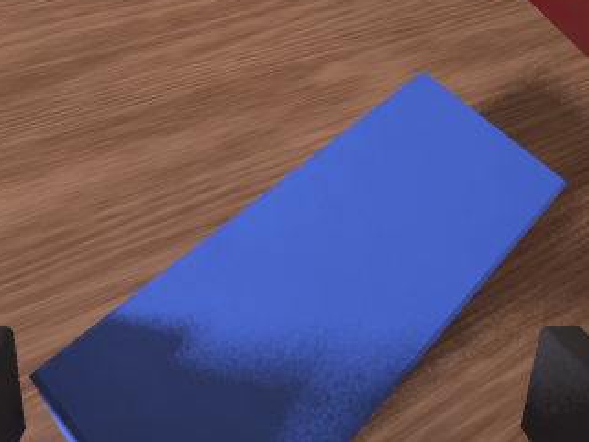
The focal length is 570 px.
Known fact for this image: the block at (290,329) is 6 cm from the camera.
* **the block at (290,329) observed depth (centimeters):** 6
